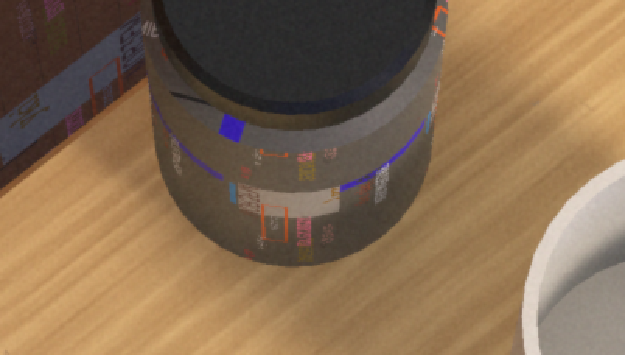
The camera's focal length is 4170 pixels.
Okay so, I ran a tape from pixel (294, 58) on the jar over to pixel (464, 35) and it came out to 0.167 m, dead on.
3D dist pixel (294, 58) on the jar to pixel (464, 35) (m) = 0.167
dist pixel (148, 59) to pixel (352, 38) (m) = 0.063
